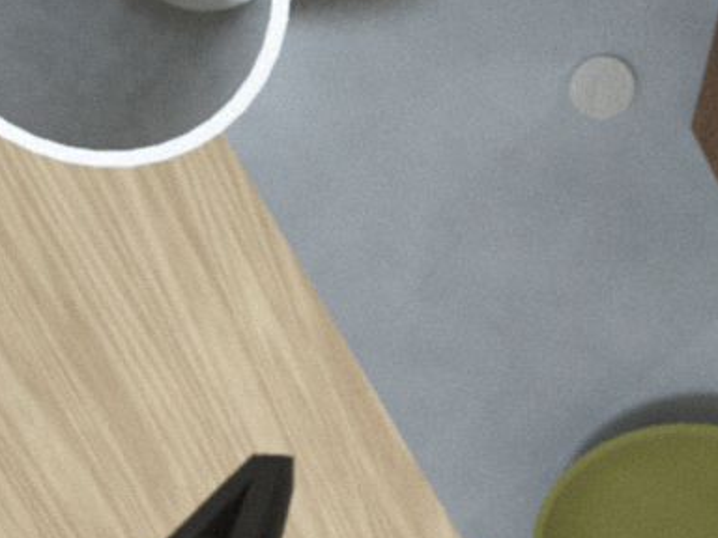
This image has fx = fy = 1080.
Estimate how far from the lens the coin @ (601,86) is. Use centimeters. 30.2 centimeters
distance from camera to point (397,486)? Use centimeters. 37.4 centimeters
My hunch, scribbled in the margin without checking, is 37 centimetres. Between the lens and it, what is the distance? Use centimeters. 37.4 centimeters
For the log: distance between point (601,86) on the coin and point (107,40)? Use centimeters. 13.4 centimeters
